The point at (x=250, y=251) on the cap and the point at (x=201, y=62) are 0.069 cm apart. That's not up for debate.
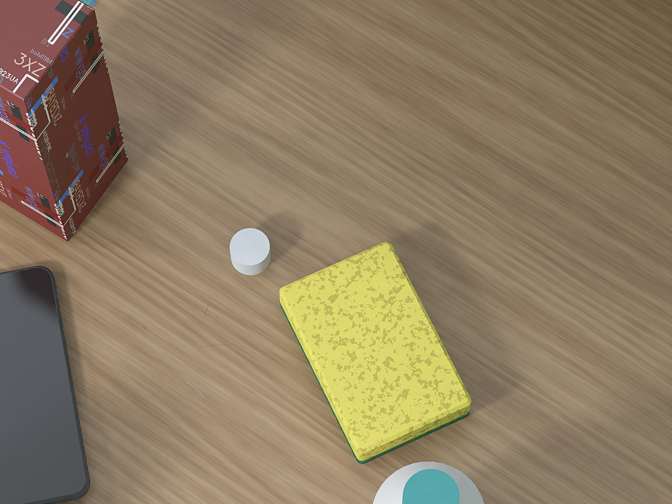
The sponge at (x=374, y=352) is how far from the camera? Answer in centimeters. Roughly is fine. Somewhere near 136 cm.
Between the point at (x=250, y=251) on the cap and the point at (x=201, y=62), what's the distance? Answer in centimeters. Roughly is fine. It looks closer to 14 cm, so I'd double-check that 0.069 cm.
